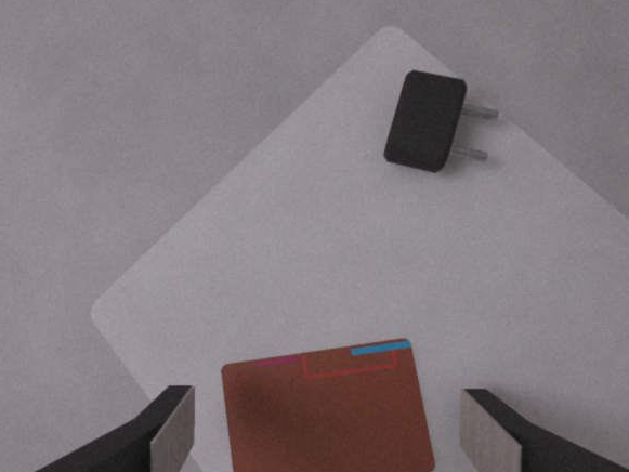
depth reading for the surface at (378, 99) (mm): 179
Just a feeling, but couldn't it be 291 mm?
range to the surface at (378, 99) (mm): 179
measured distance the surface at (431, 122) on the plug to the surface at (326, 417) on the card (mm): 132
